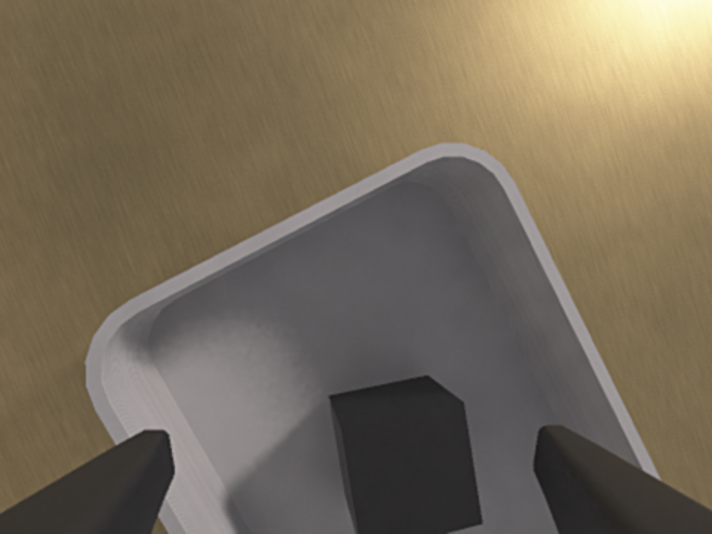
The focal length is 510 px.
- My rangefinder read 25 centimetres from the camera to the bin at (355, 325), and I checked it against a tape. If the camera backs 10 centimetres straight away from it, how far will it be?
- 35 centimetres
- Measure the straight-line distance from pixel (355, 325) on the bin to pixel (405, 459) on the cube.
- 7.1 centimetres
